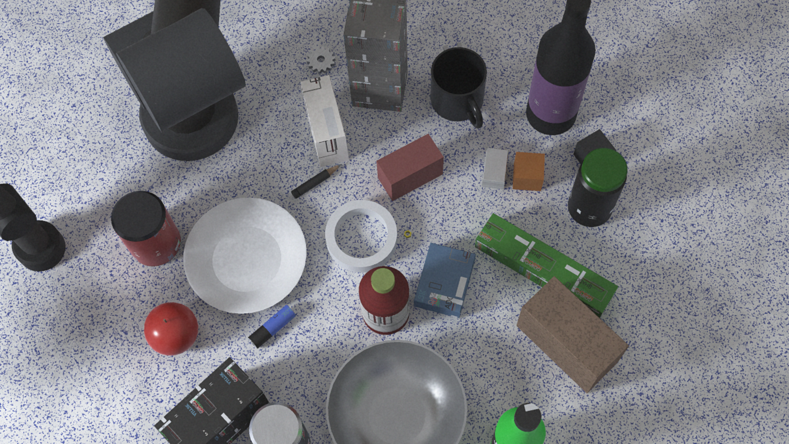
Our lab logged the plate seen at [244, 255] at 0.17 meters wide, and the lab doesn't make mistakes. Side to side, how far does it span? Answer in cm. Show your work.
True span = 17.0 cm (from the question)
No estimate is needed, so the answer is 17.0 cm.
